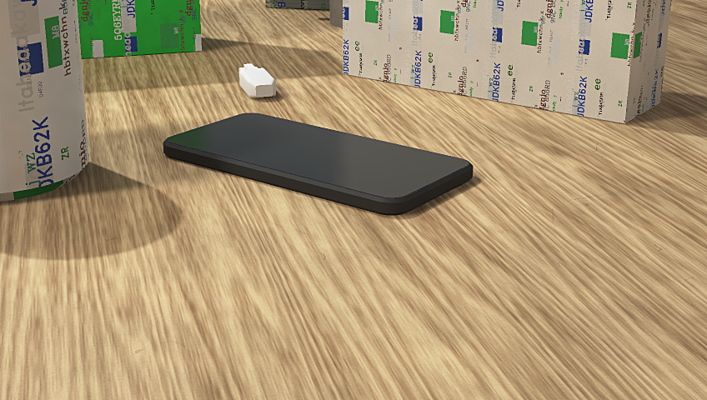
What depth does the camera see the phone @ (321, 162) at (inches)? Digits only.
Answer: 21.2
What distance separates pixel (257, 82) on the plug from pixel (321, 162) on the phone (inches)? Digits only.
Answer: 6
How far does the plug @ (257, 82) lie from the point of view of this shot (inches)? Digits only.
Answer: 26.5
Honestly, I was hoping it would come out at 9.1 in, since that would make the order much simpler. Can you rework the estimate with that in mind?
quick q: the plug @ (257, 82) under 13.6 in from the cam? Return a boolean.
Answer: false
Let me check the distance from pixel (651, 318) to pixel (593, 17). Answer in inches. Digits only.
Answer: 10.6
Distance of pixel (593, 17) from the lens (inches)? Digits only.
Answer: 24.5
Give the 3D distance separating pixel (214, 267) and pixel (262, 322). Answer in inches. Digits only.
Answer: 2.1
